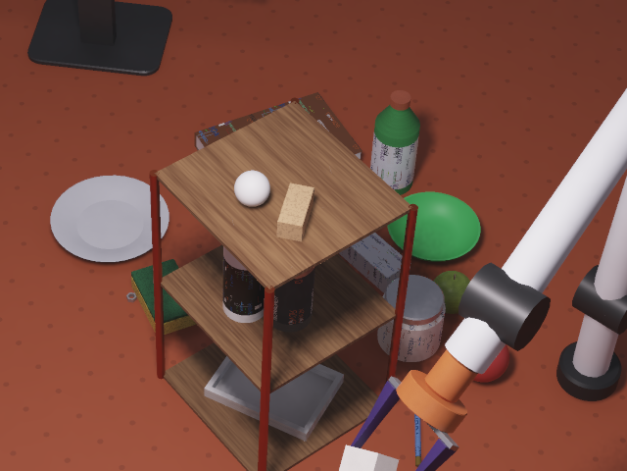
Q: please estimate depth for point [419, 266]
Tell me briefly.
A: 2.45 metres or so.
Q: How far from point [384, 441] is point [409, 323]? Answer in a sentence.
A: I'd say 0.16 metres.
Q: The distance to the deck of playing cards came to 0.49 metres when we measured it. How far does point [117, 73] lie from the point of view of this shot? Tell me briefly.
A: Maybe 2.7 metres.
